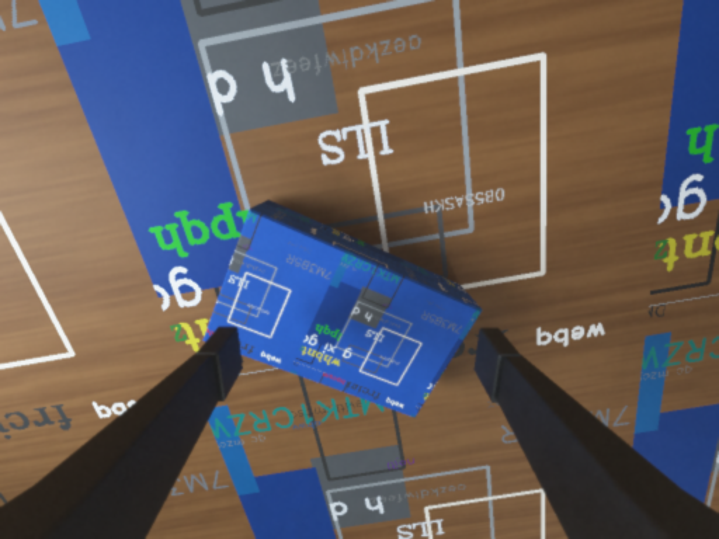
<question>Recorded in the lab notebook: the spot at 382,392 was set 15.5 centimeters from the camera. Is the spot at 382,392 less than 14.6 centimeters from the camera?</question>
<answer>No</answer>
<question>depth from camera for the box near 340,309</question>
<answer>14.1 centimeters</answer>
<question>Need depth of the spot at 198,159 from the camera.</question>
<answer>15.1 centimeters</answer>
